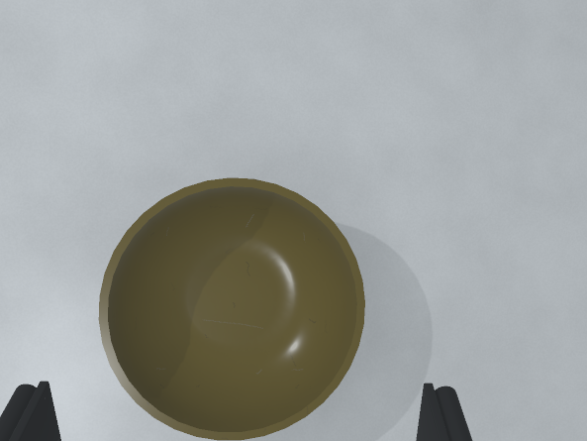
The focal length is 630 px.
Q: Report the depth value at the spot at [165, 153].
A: 0.242 meters
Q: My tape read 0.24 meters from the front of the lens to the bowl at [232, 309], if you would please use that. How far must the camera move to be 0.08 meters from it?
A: 0.16 meters
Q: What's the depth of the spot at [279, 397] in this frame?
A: 0.231 meters
